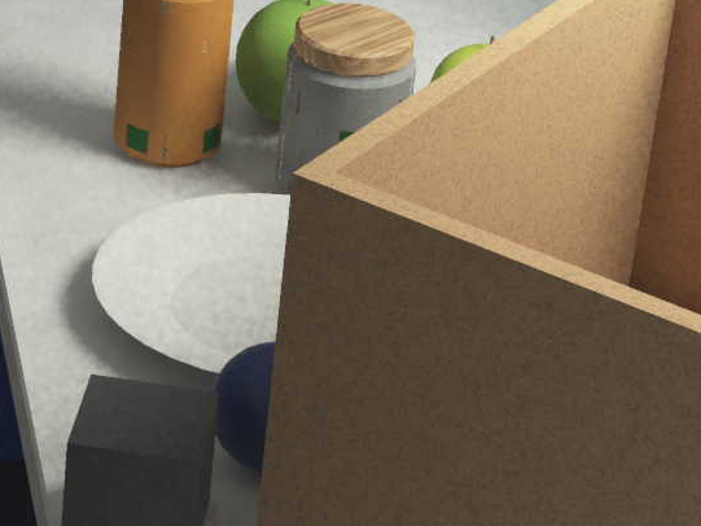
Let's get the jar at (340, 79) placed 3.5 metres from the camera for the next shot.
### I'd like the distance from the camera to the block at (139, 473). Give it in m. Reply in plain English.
Roughly 1.62 m from the viewpoint.

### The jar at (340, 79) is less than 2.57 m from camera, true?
Yep.

